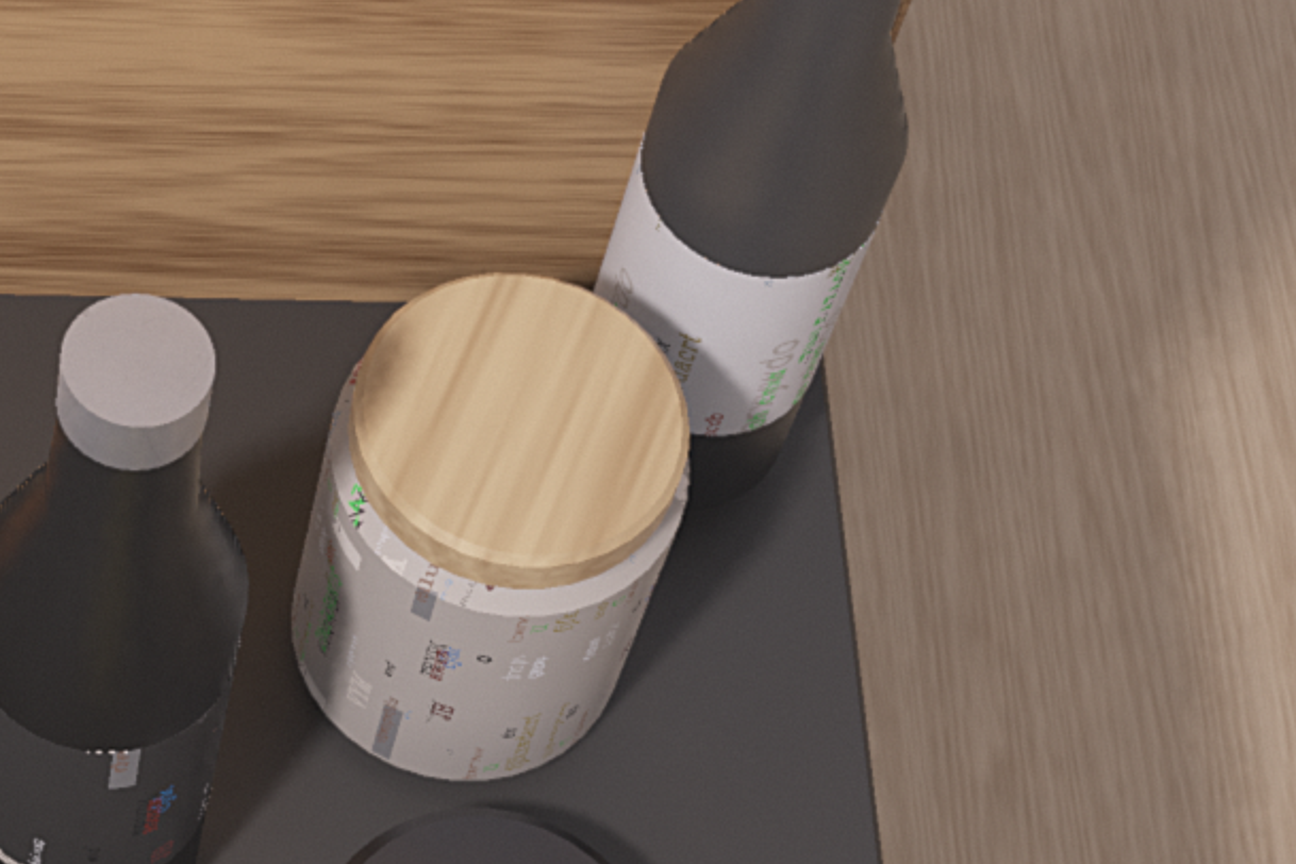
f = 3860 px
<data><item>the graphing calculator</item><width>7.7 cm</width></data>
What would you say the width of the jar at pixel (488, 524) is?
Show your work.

Distance ~ 89.5 cm
Edge pixels: (319, 474), (657, 578)
Size in pixels = sqrt((657 - 319)**2 + (578 - 474)**2) = 354 px
Physical size = distance * size in pixels / focal length = 89.5 * 354 / 3860 = 8.2 cm
